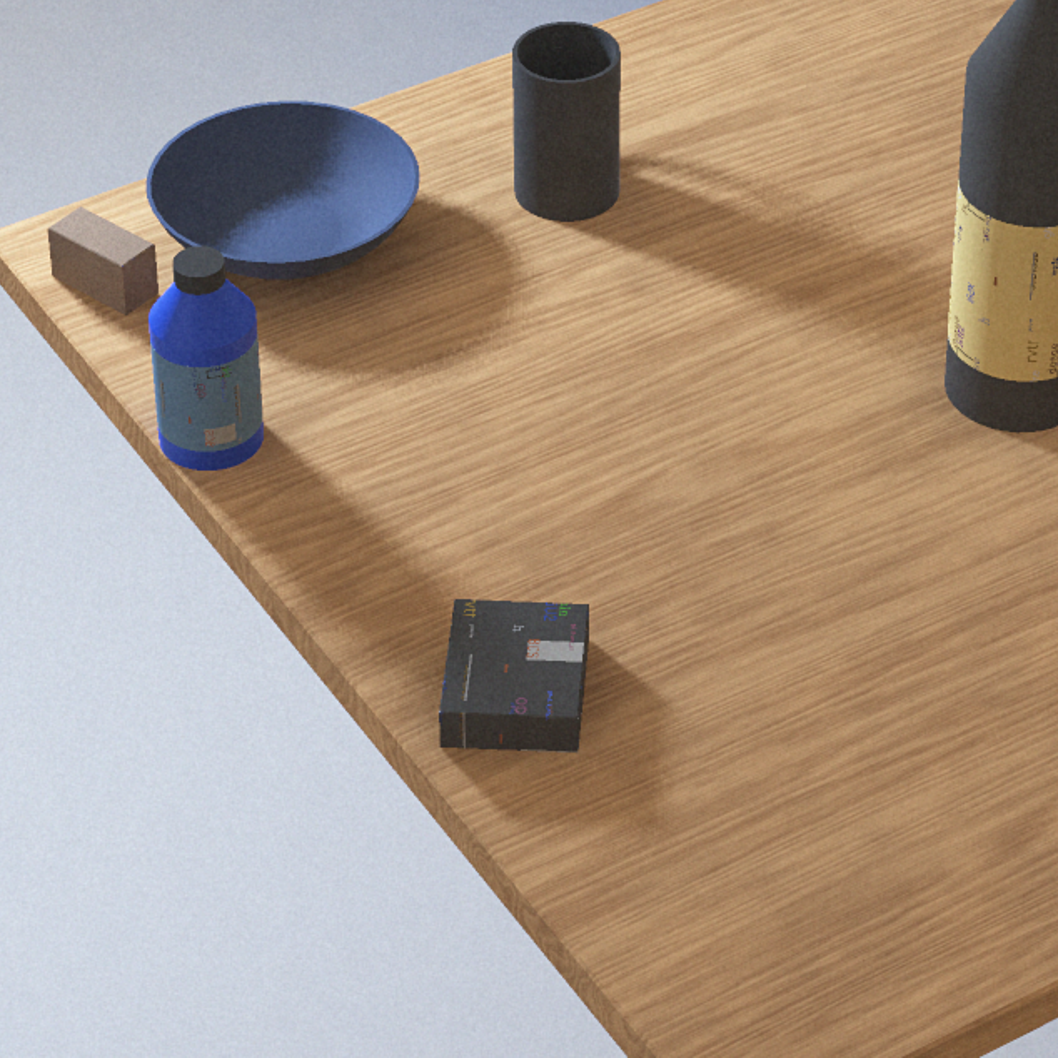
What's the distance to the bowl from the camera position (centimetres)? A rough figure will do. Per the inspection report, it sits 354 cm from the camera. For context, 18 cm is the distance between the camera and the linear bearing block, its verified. 354
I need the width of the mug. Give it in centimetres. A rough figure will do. 9
